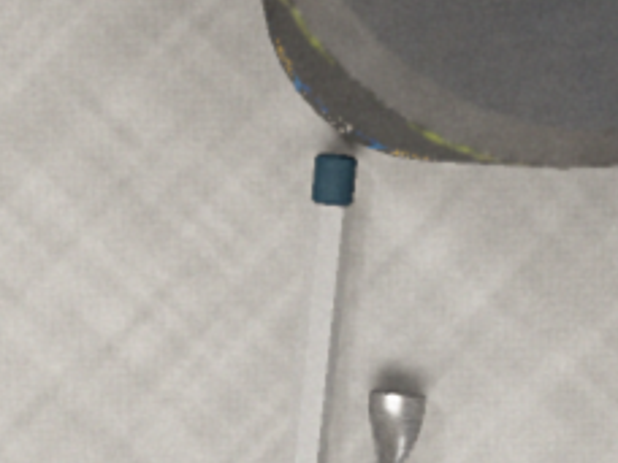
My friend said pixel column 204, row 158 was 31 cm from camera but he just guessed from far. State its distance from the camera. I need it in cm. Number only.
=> 20.8
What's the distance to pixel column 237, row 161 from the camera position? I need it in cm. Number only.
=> 20.8
